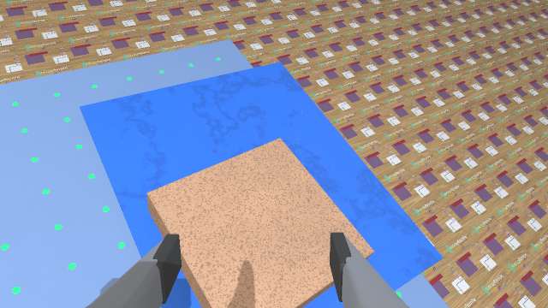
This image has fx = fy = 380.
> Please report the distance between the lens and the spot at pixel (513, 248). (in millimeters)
Approx. 1289 mm.
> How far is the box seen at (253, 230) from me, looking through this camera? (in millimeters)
Approx. 386 mm.
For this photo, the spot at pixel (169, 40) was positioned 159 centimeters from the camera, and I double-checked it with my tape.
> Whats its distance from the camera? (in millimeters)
1590 mm.
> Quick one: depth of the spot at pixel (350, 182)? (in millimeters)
Approx. 502 mm.
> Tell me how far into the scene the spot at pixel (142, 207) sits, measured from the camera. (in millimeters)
Approx. 419 mm.
